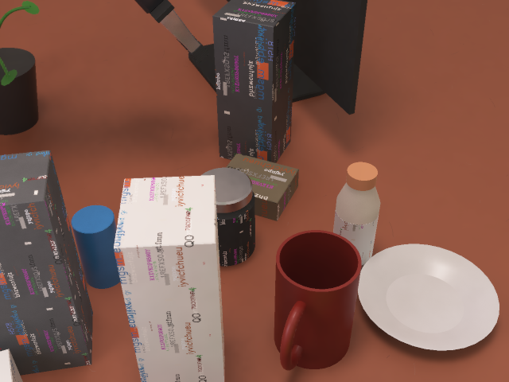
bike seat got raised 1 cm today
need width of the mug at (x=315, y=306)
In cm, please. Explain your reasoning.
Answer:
Depth: about 55.9 cm
Opposite edges: (275, 299), (355, 301)
Apparent span = sqrt((355 - 275)^2 + (301 - 299)^2) = 80 px
Focal length: about 630 px
Real span = depth * apparent span / focal length = 55.9 * 80 / 630 = 7.1 cm
